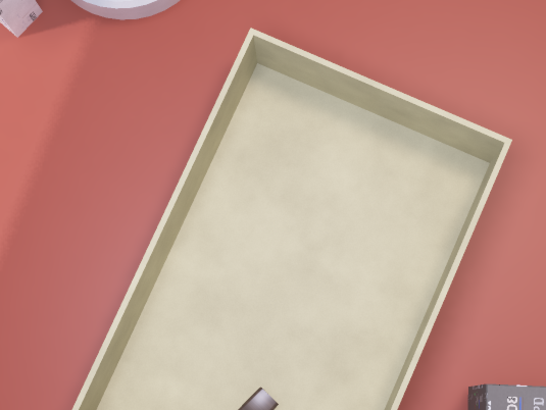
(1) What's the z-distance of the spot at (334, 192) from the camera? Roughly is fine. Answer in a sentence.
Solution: The camera is separated from the spot at (334, 192) by 93 centimetres.
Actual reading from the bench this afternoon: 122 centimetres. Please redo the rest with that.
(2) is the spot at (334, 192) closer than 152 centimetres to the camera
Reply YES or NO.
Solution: YES
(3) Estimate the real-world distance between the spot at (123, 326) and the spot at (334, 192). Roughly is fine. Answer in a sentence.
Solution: Between the spot at (123, 326) and the spot at (334, 192), the distance is 24 centimetres.
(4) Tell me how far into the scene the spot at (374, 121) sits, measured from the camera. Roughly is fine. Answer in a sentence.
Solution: The range from the camera to the spot at (374, 121) is 123 centimetres.
